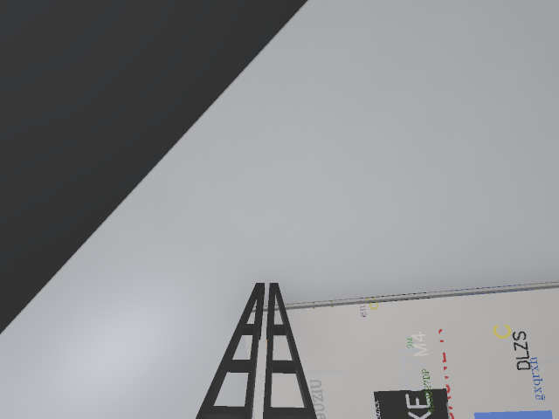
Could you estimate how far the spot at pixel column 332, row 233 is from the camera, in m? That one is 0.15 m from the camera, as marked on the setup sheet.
0.15 m
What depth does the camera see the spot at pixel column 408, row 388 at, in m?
0.136 m
